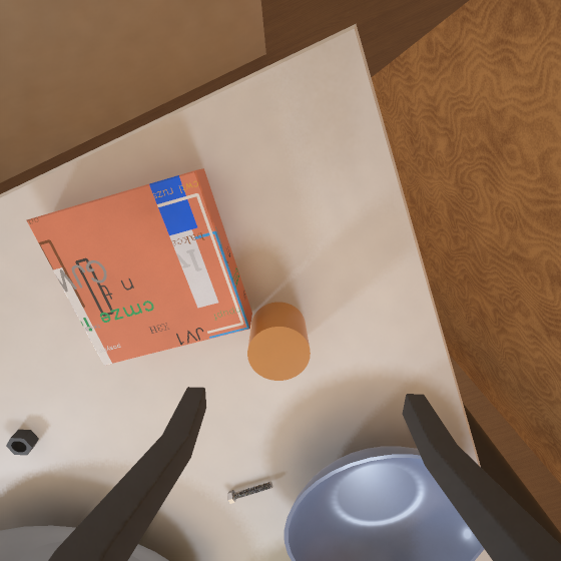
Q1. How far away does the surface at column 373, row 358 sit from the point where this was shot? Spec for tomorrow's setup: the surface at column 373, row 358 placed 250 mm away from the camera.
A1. 237 mm

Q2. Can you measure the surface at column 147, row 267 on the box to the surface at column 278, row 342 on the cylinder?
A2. 83 mm

